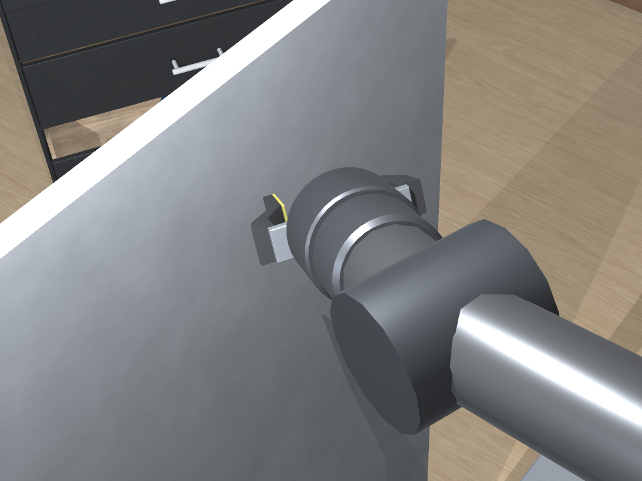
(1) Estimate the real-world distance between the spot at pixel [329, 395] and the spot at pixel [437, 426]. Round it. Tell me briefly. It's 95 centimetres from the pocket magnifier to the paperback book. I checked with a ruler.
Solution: roughly 104 centimetres
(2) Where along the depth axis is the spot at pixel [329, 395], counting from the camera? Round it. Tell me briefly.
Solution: Depth: 104 centimetres.
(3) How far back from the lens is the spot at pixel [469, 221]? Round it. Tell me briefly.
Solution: About 237 centimetres.
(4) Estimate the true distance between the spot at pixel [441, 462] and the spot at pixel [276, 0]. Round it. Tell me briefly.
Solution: About 91 centimetres apart.
